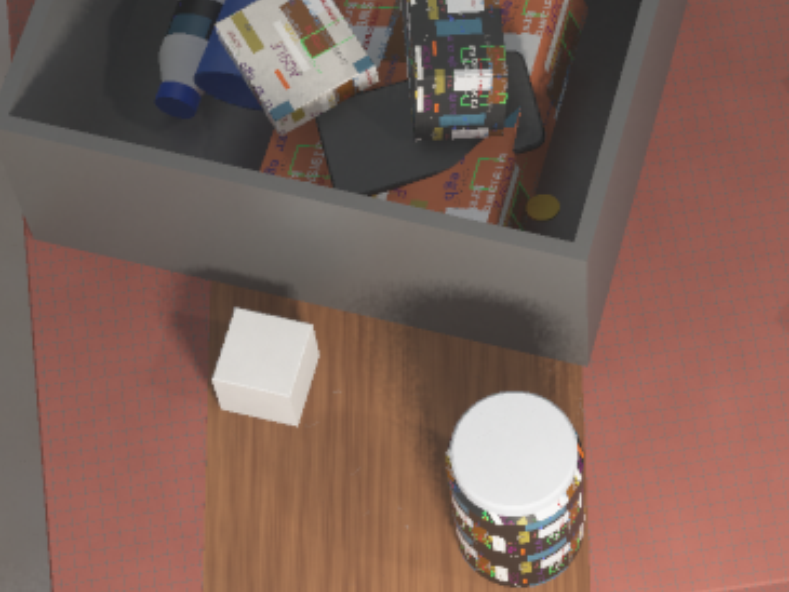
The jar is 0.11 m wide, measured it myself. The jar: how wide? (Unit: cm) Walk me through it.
Real size ≈ 11.0 cm (given)
So the width is 11.0 cm.
